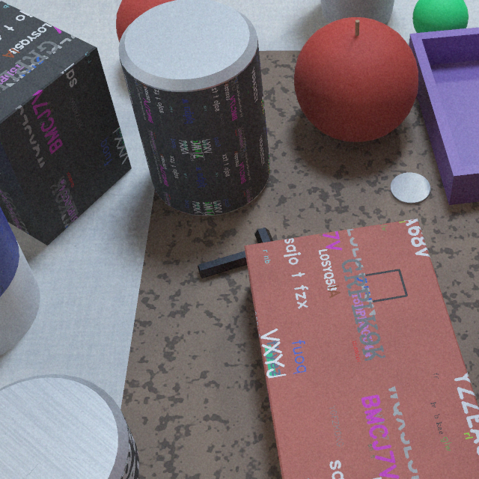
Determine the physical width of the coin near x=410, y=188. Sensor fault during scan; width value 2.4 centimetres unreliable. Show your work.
Distance from the camera ≈ 53.9 cm
Opposite edges: (390, 188), (429, 188)
Span in pixels = 429 - 390 = 39 px
Focal length ≈ 860 px
True span = distance from the camera × span in pixels / focal length = 53.9 × 39 / 860 = 2.4 cm
